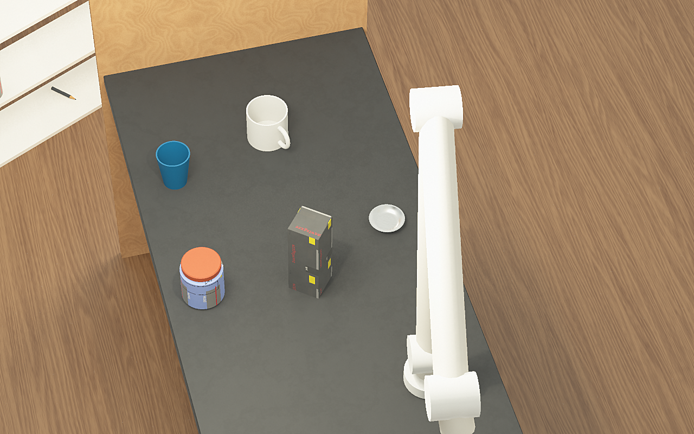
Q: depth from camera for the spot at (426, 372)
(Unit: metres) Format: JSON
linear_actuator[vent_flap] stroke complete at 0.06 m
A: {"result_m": 3.79}
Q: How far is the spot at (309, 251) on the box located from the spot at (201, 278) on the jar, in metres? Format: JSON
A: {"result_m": 0.23}
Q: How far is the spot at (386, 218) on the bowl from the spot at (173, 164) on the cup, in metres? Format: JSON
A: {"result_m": 0.48}
